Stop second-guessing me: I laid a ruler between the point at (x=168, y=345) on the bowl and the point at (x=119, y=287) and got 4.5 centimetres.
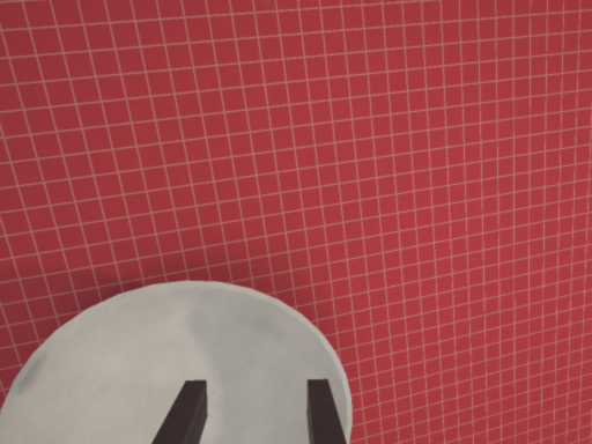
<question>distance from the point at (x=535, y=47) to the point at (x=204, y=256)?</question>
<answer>25 centimetres</answer>
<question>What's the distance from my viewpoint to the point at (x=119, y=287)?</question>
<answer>21 centimetres</answer>
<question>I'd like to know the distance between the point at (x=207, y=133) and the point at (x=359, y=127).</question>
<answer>9 centimetres</answer>
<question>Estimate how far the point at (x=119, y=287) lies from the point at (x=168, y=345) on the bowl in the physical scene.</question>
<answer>4.5 centimetres</answer>
